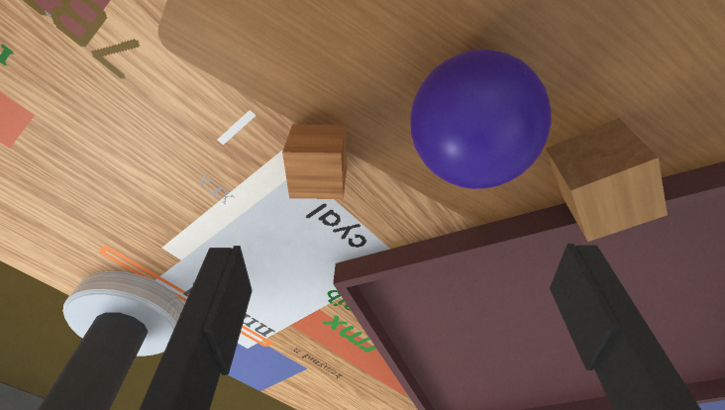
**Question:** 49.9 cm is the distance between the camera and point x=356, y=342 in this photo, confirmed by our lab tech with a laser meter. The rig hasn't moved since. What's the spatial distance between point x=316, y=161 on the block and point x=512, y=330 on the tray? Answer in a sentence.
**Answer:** I get 32.1 cm.

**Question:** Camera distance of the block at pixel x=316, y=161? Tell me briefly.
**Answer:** 28.8 cm.

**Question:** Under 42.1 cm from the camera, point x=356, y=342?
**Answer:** No.

